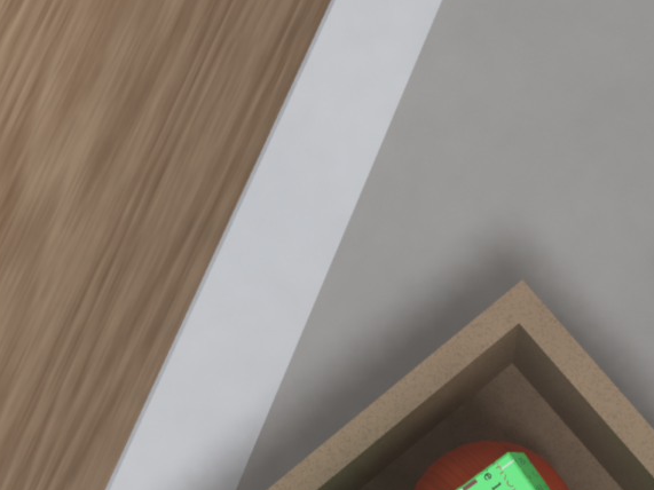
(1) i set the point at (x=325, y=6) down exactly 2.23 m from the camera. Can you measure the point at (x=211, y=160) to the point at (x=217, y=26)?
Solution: 0.09 m
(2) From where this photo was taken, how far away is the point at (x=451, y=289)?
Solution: 1.4 m.
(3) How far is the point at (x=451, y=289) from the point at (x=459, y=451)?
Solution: Straight line: 0.09 m.
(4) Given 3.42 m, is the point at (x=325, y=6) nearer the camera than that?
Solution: Yes.
